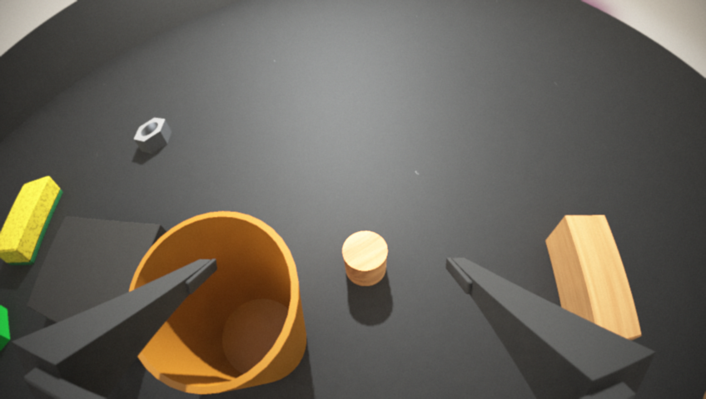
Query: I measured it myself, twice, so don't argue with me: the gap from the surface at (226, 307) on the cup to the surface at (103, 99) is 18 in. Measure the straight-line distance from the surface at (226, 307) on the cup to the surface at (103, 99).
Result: 18 in
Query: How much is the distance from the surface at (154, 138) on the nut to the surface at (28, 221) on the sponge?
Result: ~6.8 in
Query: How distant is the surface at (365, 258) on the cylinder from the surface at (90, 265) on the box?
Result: ~7.5 in
